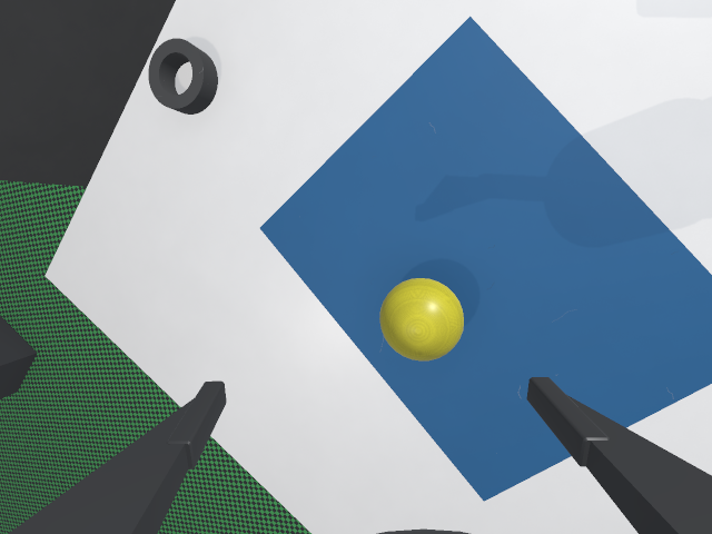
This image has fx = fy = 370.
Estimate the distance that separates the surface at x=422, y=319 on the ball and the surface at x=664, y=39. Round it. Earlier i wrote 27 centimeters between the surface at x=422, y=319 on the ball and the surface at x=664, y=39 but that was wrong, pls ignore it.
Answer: The distance is about 22 centimeters.
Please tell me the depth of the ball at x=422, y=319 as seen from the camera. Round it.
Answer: I'd estimate 23 centimeters.
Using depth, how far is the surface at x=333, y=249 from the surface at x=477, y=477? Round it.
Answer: It's about 21 centimeters.
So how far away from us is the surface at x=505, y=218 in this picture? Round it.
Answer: It's about 27 centimeters away.
